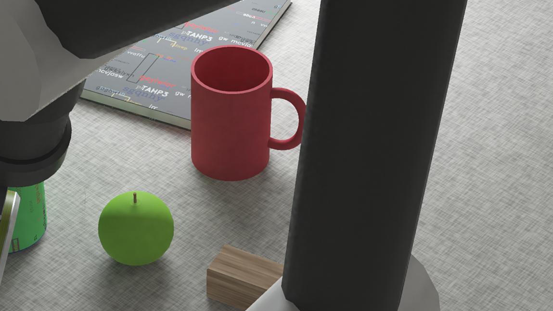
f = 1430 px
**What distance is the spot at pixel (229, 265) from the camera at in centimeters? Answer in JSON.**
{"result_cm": 118.7}

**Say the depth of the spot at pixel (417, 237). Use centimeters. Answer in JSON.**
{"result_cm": 127.1}

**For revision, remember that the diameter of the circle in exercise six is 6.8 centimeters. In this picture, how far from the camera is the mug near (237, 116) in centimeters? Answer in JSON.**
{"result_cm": 127.1}

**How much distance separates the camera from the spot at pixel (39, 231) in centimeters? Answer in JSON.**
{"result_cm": 124}

